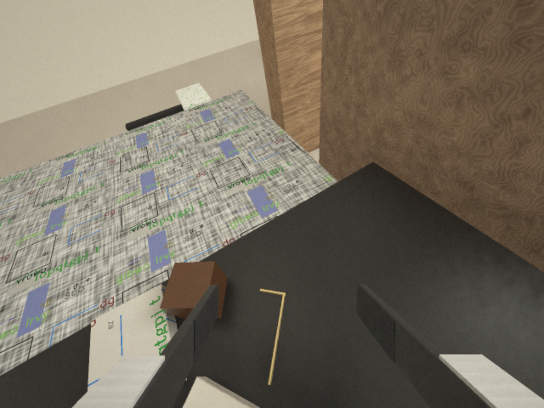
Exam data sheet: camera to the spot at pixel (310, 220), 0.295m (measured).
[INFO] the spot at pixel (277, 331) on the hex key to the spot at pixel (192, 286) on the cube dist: 0.095m
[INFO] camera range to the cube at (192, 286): 0.213m
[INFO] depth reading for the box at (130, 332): 0.218m
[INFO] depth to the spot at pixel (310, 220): 0.295m
